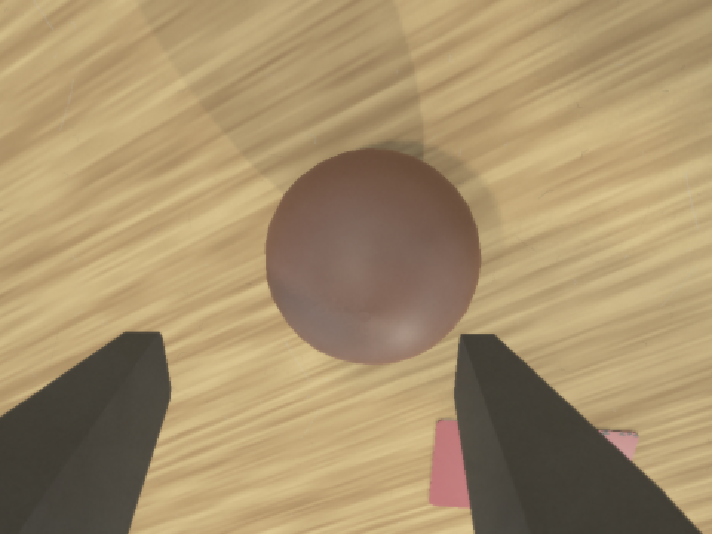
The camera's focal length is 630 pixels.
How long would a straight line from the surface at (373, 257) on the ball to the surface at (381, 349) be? 2.9 centimetres
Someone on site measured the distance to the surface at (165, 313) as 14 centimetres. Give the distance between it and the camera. 14 centimetres
